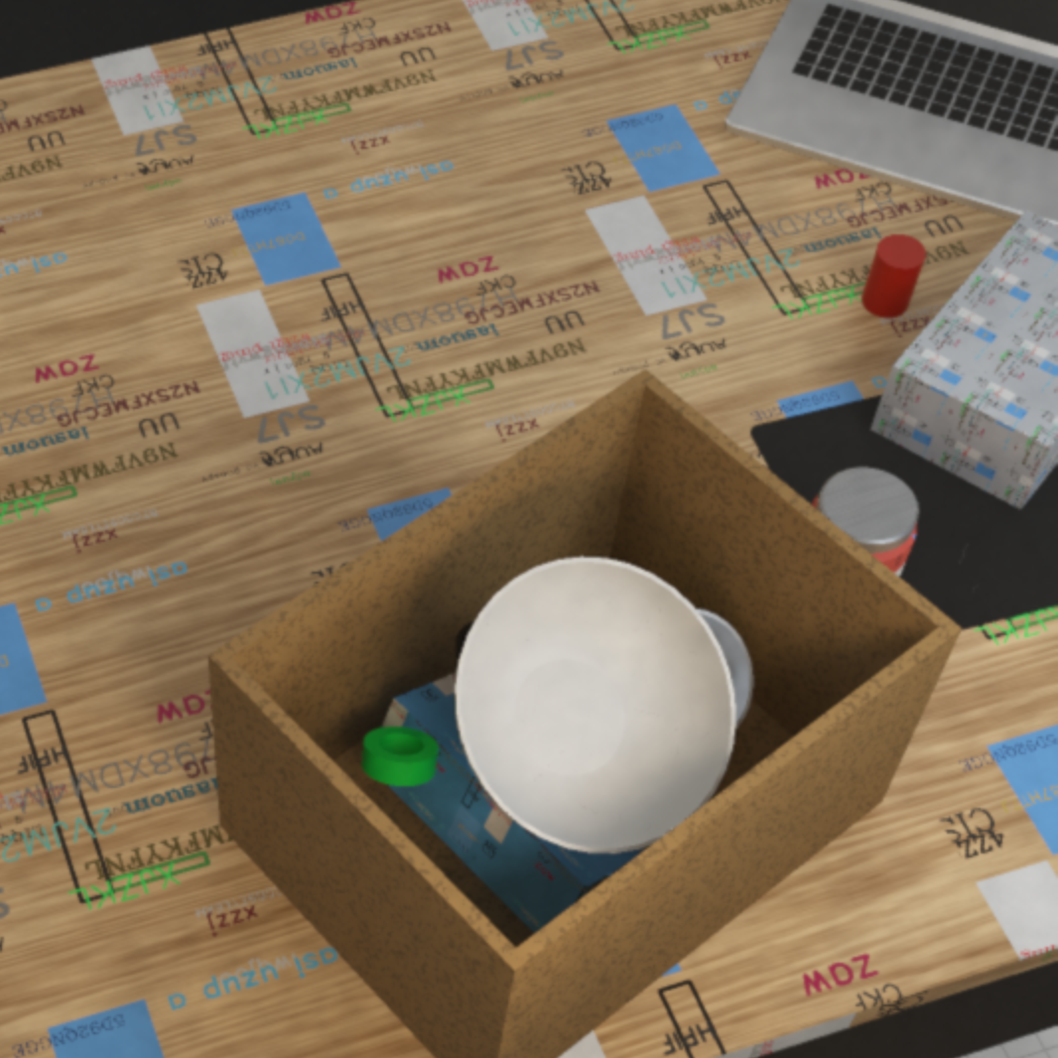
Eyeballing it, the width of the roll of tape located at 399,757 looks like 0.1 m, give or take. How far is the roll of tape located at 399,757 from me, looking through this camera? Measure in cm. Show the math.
Physical size ≈ 5.0 cm
Opposite edges: (364, 756), (435, 756)
Size in the image = 435 − 364 = 71 px
Focal length ≈ 2040 px
Distance from the camera = focal length × physical size ÷ size in the image = 2040 × 5.0 ÷ 71 = 143.7 cm
